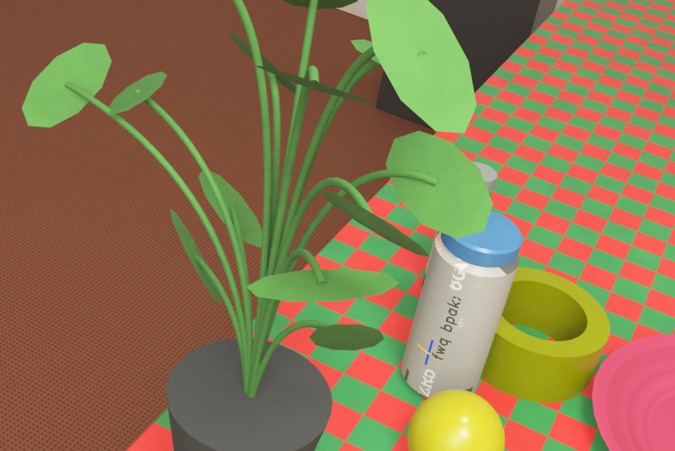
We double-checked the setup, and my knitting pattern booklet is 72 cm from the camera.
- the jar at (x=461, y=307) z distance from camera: 69.1 cm
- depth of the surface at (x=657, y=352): 81.9 cm
